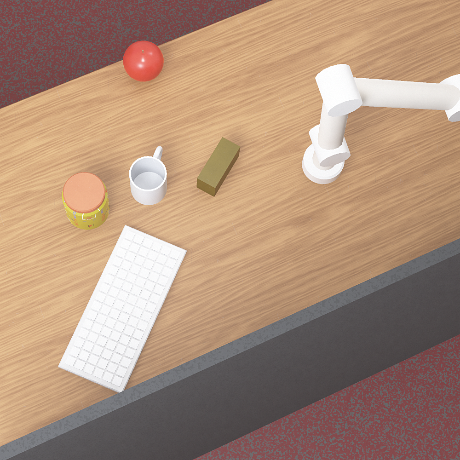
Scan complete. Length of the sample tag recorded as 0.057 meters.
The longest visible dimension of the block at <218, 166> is 0.11 meters.
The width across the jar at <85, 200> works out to 0.08 meters.
